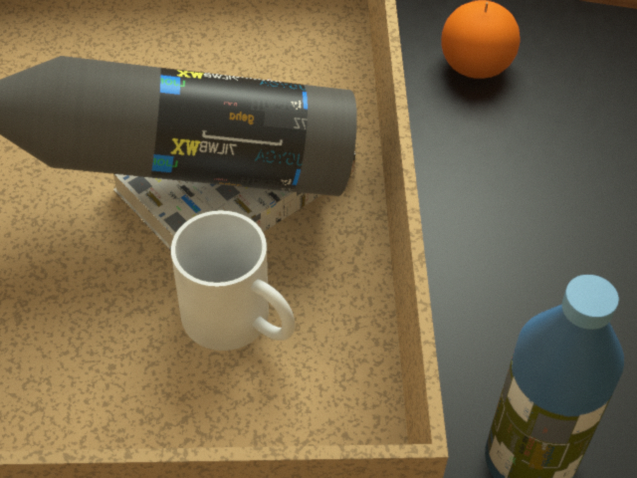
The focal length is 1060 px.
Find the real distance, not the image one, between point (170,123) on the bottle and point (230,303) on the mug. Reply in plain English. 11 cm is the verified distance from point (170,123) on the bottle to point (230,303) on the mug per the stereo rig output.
The stated value is 11 cm.

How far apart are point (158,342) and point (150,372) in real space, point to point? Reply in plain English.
2.2 cm

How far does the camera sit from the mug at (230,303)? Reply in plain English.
The camera is 59.4 cm from the mug at (230,303).

